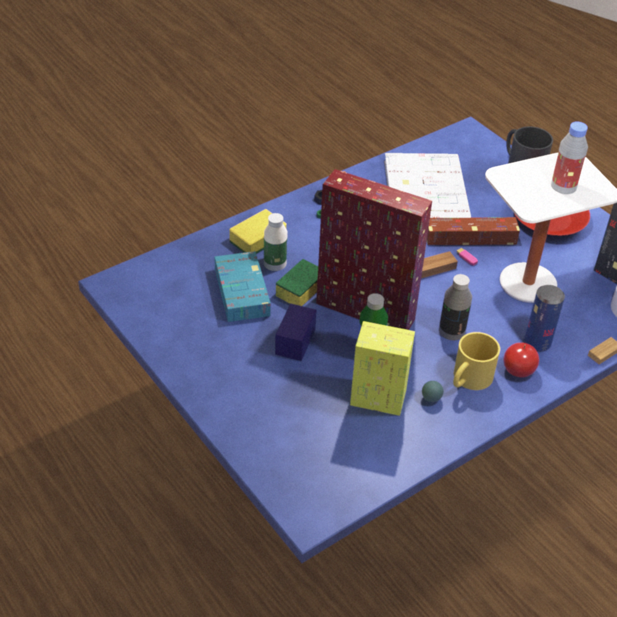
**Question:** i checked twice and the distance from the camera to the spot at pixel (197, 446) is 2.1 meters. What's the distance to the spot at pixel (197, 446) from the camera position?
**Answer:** 2.1 meters.

